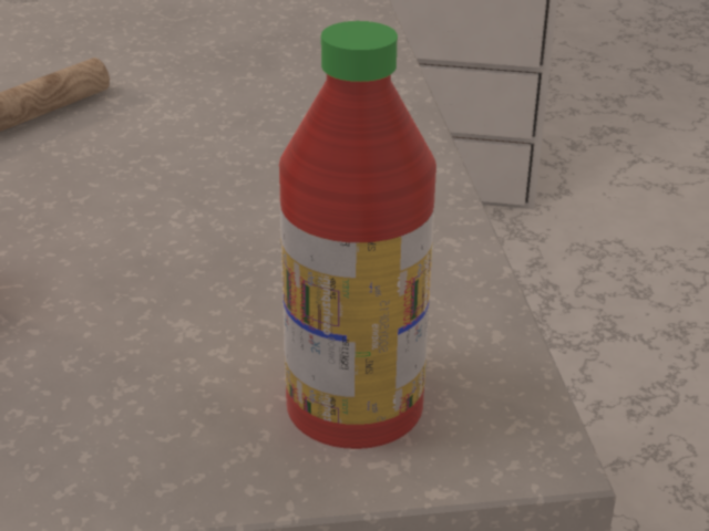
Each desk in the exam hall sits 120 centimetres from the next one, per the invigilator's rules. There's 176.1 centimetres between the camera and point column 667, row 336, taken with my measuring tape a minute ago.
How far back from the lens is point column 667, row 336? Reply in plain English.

Using the given value, 176.1 centimetres.

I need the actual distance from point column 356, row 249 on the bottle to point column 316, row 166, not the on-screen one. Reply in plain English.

It comes to 3.7 centimetres.

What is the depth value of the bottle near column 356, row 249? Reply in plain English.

That's 46.1 centimetres.

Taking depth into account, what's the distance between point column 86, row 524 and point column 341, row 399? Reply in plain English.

12.1 centimetres

